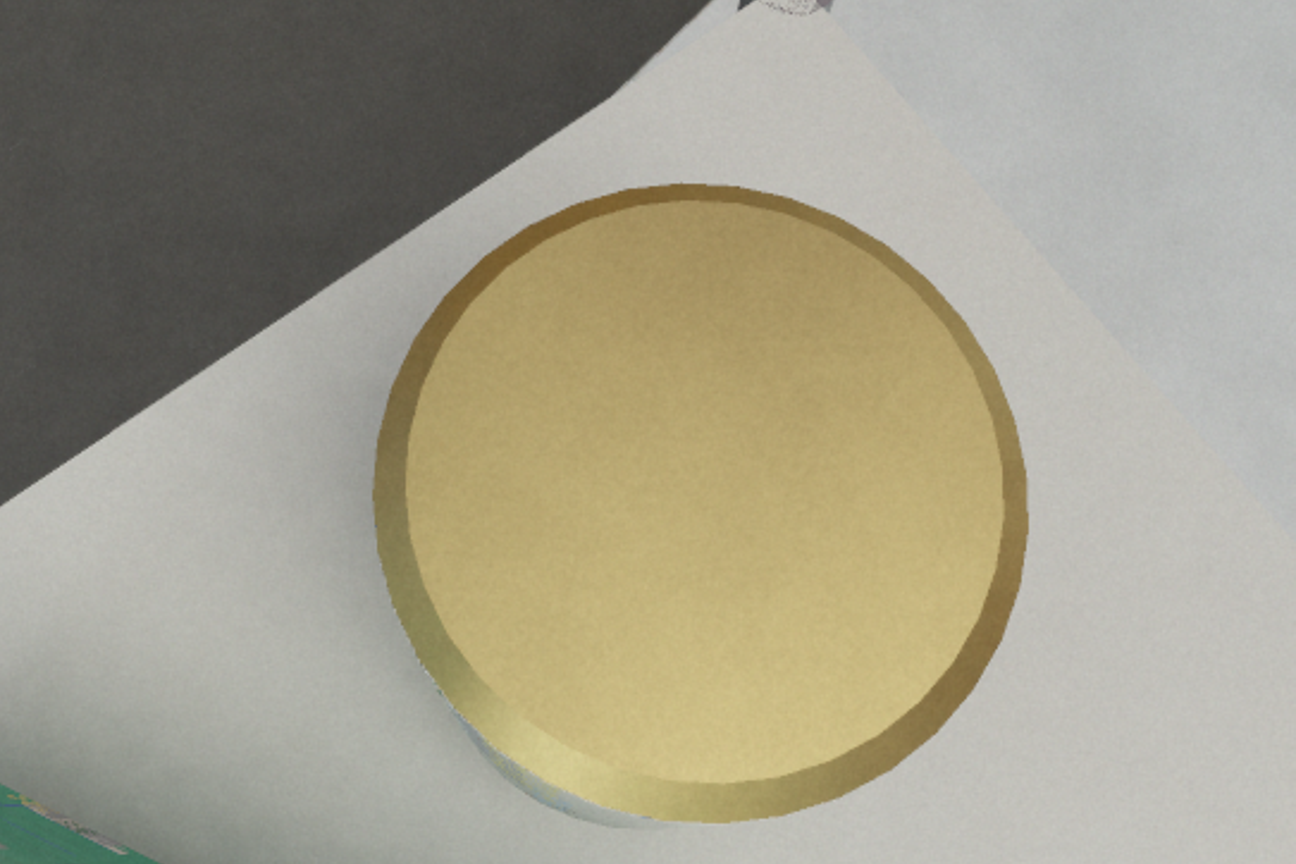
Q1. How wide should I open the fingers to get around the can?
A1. That'd be about 7 centimeters.

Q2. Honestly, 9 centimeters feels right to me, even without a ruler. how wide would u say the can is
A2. I'd put it at 7 centimeters.

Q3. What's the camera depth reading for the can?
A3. Estimated at 16 centimeters.

